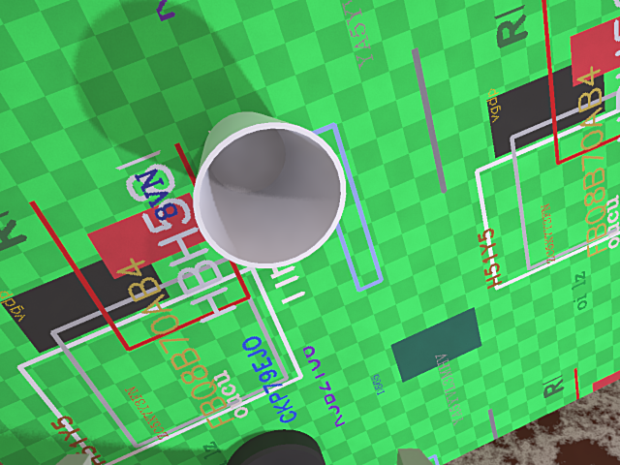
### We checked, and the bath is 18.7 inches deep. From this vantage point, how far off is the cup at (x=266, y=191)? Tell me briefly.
It's about 13.8 inches away.

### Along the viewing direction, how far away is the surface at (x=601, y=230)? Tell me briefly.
Approximately 18.1 inches.

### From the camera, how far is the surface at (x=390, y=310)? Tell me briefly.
17.1 inches from the camera.

